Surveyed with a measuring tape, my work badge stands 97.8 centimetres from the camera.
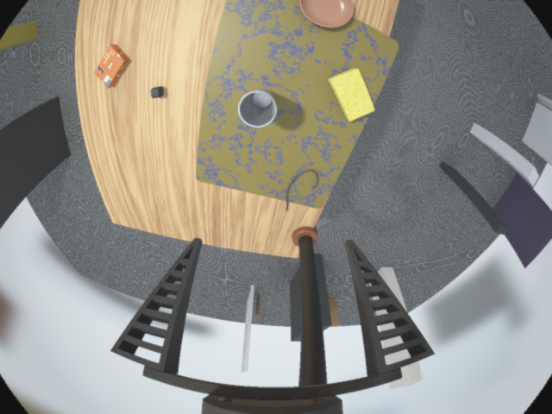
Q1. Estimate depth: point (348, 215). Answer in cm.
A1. Point (348, 215) sits 172.6 centimetres from the camera.

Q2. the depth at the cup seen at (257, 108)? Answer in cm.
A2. The cup seen at (257, 108) has a depth from the camera of 39.6 centimetres.

